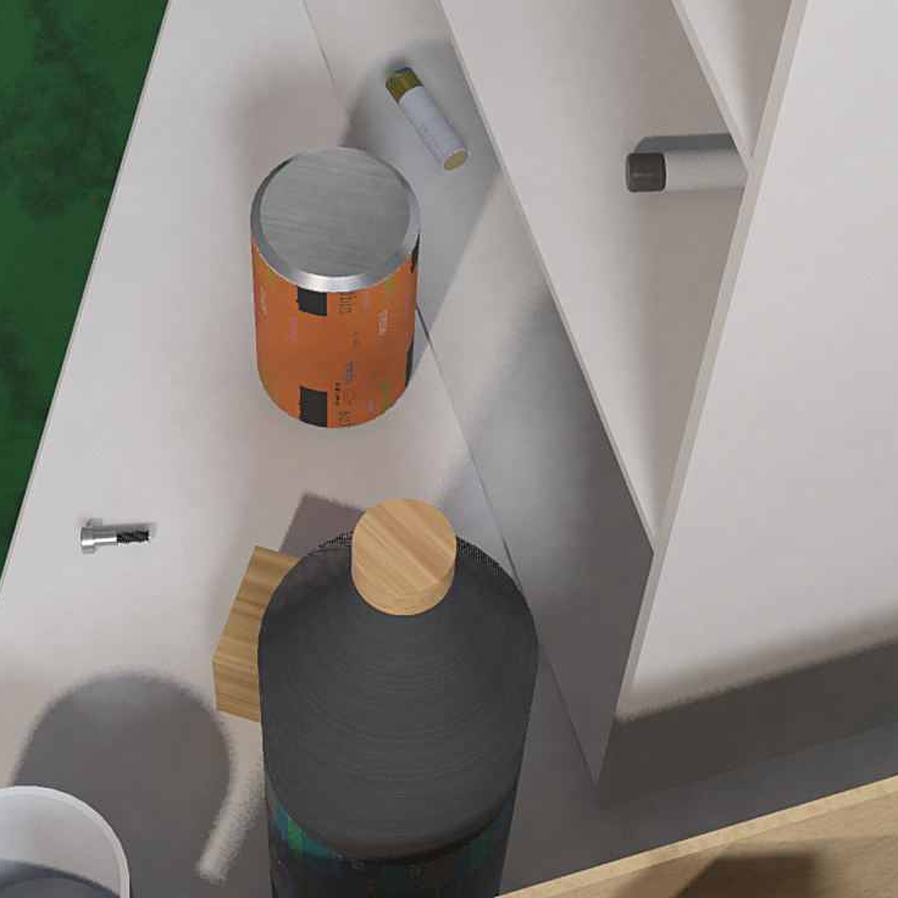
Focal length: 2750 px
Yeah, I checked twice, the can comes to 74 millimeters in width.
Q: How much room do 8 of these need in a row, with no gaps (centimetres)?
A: 59.2 centimetres
